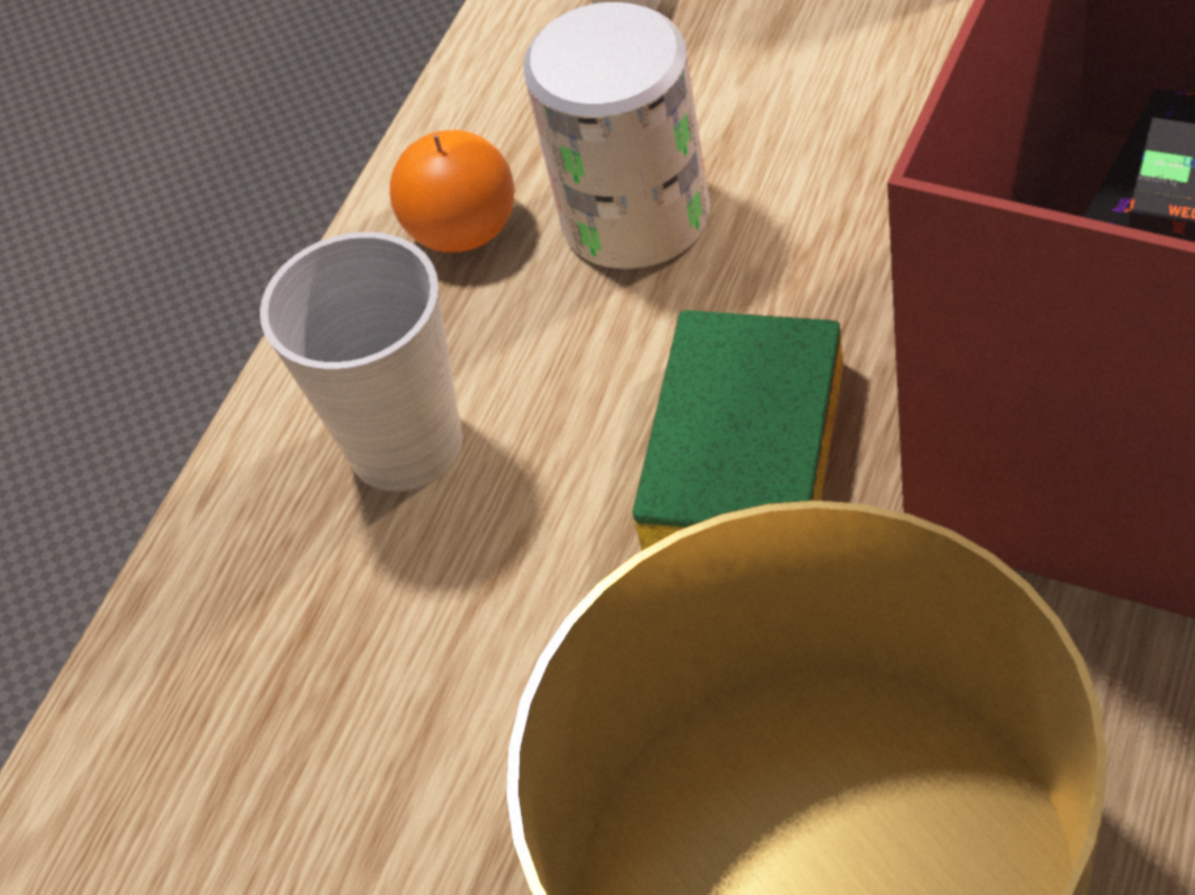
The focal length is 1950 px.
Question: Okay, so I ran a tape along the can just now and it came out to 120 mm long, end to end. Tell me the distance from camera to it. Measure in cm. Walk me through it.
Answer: True size = 12.0 cm (given)
Edges: (595, 4), (639, 267)
Size in pixels = sqrt((639 - 595)**2 + (267 - 4)**2) = 267 px
Depth = focal length * true size / size in pixels = 1950 * 12.0 / 267 = 87.6 cm
